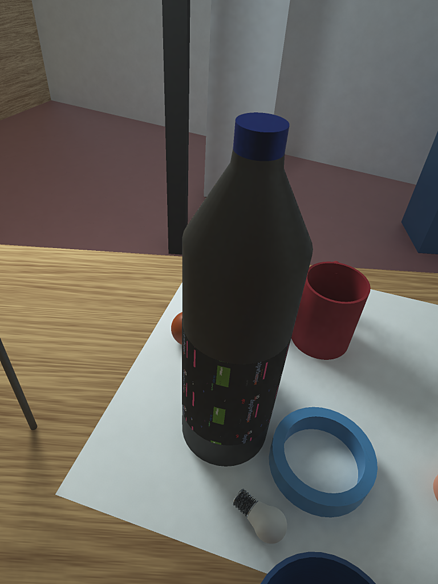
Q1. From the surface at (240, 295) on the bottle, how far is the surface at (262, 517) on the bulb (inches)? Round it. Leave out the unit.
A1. 8

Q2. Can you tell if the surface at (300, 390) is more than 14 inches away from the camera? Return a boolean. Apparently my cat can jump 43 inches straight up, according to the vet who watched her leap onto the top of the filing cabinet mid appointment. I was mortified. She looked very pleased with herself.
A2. true

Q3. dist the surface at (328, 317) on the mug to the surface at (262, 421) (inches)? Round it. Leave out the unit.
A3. 6

